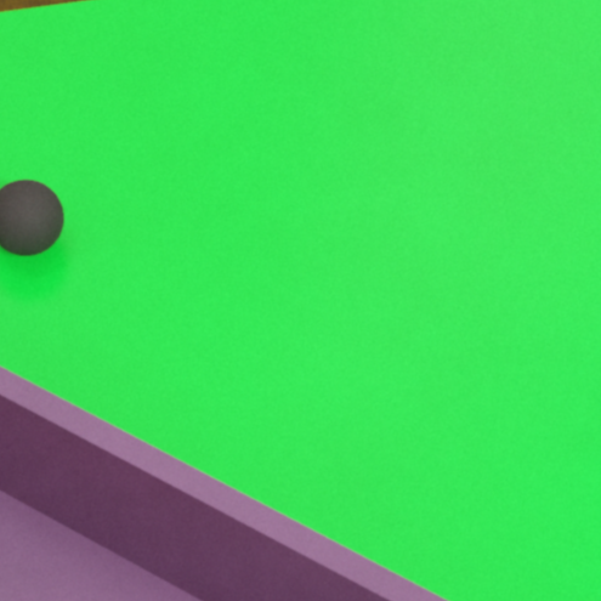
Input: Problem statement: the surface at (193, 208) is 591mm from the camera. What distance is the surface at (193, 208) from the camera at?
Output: 591mm
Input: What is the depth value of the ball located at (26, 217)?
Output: 559mm
